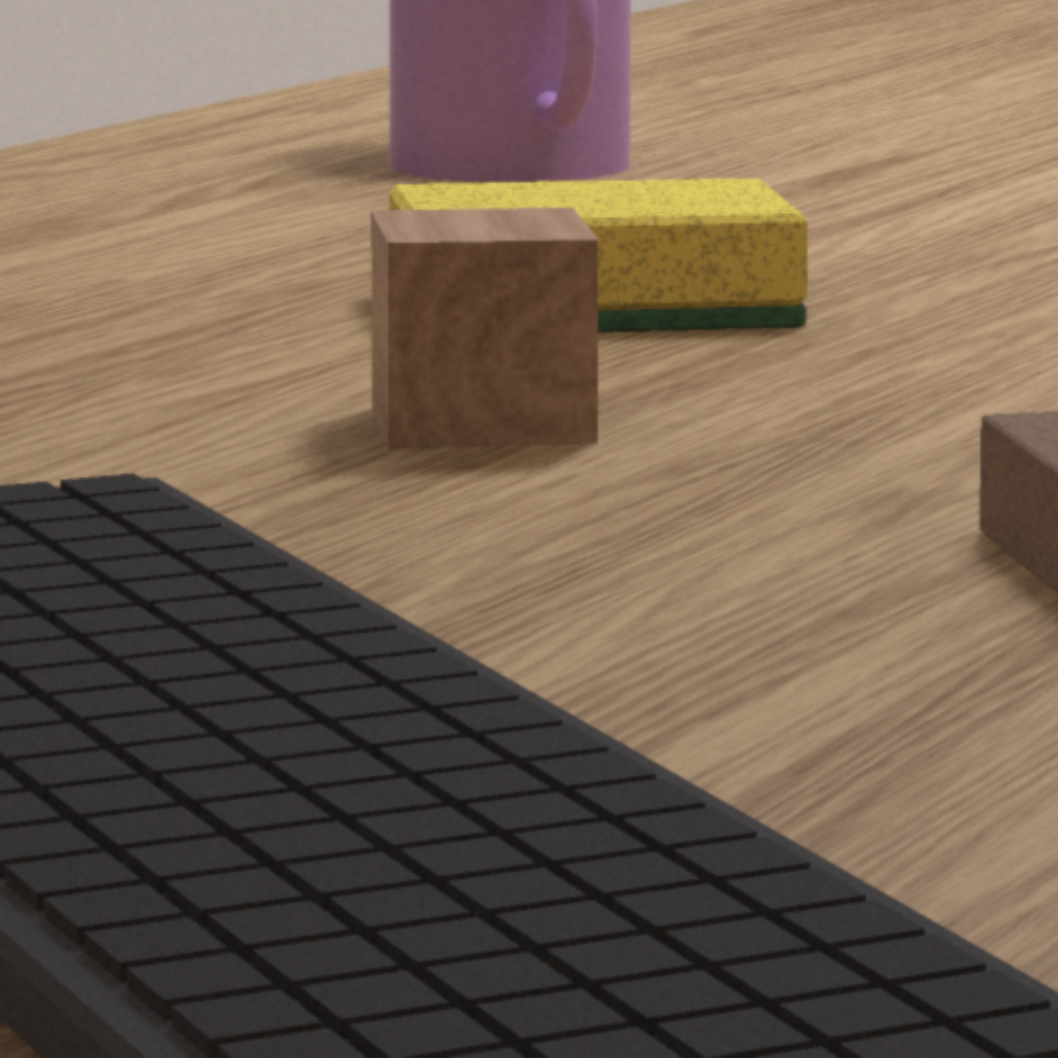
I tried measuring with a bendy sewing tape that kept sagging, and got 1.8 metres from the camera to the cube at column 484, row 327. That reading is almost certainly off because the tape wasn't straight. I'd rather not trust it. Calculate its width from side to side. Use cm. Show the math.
Distance: about 113.5 cm
Edges: (371, 328), (596, 328)
Size in pixels = 596 - 371 = 225 px
Focal length: about 4790 px
Physical size = distance * size in pixels / focal length = 113.5 * 225 / 4790 = 5.3 cm
